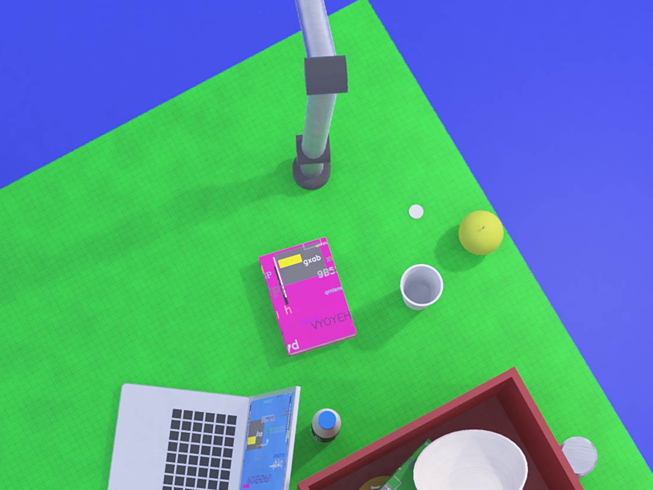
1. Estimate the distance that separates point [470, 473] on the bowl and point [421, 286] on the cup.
0.38 metres.
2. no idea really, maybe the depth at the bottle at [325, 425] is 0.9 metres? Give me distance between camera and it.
3.01 metres.
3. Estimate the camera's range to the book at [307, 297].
3.16 metres.
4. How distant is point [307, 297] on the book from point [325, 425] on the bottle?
0.26 metres.
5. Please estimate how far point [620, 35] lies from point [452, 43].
0.4 metres.
